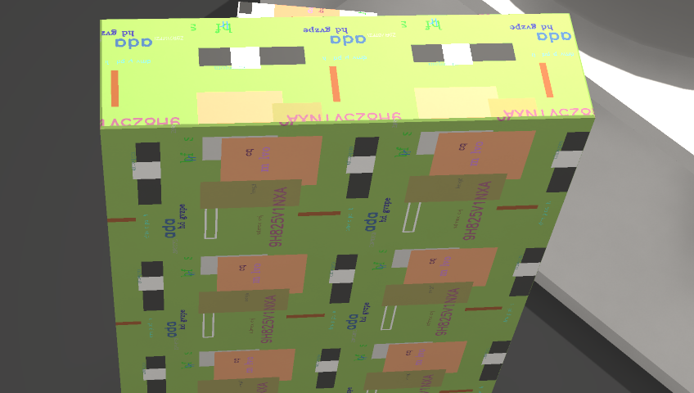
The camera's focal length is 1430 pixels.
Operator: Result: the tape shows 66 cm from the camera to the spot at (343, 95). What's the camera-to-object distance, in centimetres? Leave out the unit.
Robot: 66
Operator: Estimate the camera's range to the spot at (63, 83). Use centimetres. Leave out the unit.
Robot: 113.5
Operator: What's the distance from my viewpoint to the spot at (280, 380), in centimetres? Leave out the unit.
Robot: 85.3
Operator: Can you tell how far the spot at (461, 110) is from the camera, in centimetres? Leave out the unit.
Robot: 66.1
